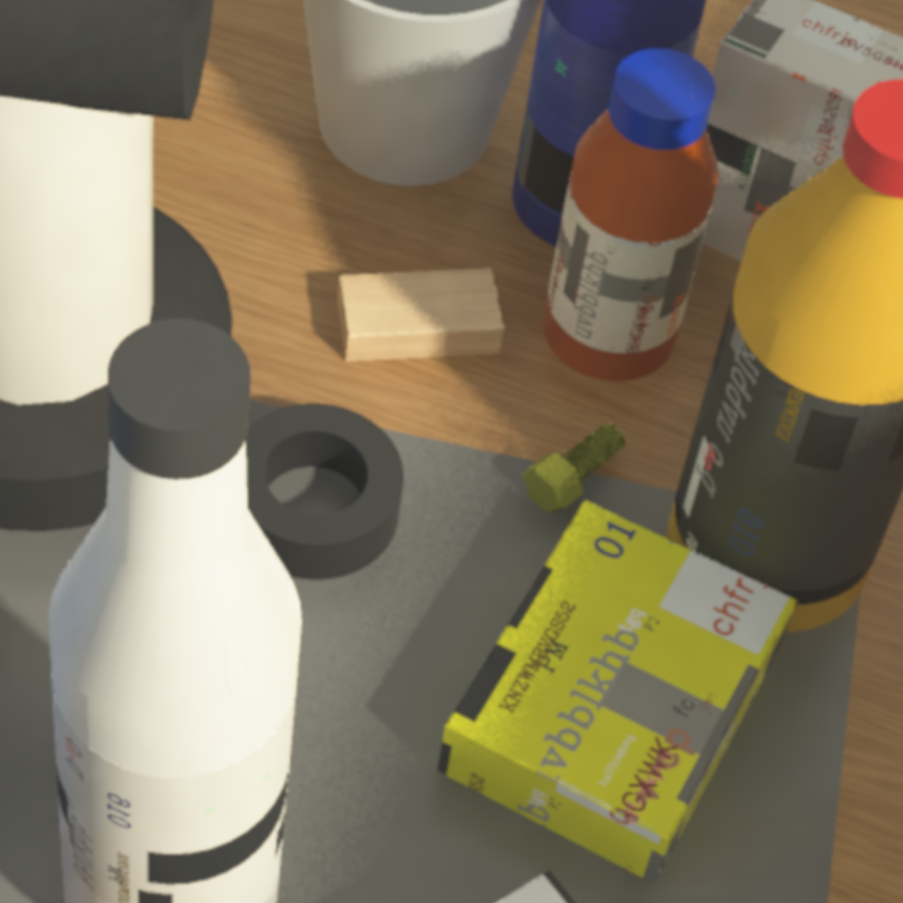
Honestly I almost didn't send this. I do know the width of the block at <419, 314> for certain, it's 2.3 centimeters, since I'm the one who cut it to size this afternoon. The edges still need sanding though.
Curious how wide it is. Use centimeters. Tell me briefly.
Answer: In reality, the block at <419, 314> is 2.3 centimeters wide.
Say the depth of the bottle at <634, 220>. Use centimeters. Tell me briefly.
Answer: The camera sees the bottle at <634, 220> at a depth of 60.8 centimeters.
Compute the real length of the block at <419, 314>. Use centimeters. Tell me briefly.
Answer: Along its longest axis, the block at <419, 314> measures 4.3 centimeters.
